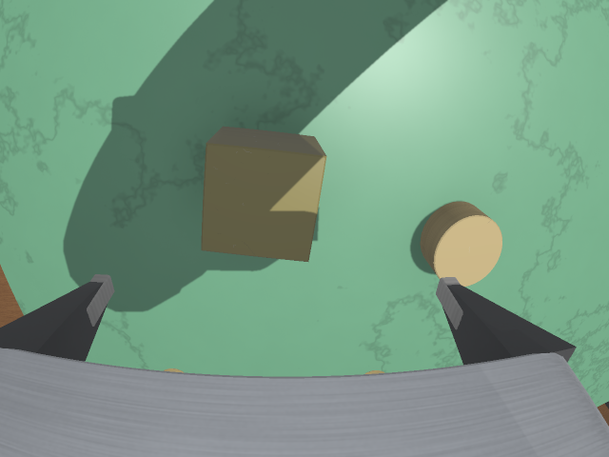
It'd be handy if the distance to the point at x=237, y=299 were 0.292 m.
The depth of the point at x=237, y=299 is 0.248 m.
